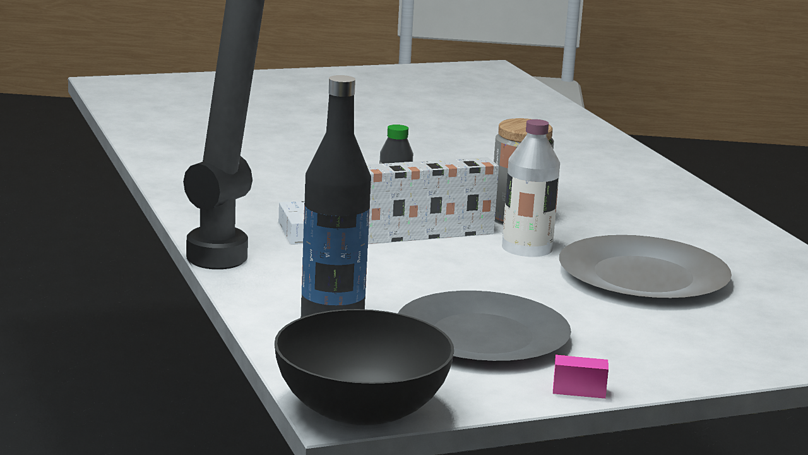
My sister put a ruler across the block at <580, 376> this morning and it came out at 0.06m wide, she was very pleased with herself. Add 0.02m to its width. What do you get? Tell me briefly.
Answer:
Going by the figure you gave, it's 0.08m.
